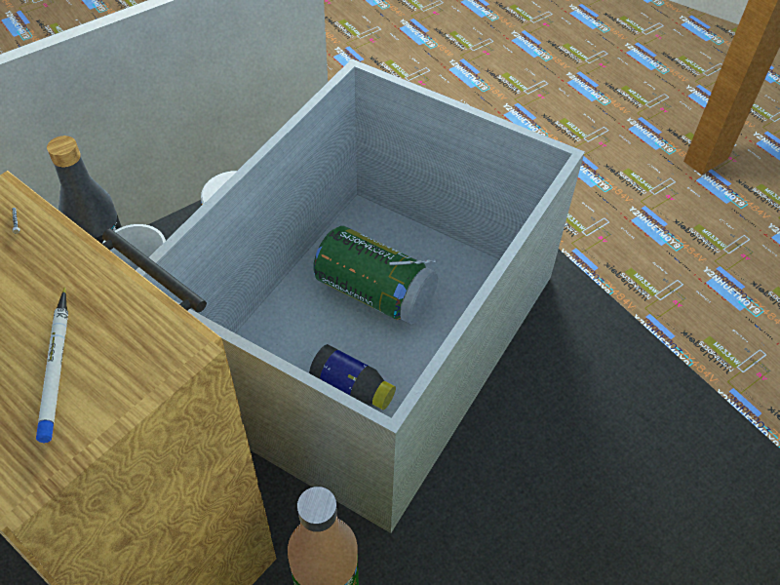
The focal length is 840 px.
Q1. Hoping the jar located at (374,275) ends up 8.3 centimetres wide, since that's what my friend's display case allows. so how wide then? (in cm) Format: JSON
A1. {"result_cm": 7.4}

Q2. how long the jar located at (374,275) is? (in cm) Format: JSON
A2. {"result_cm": 15.1}

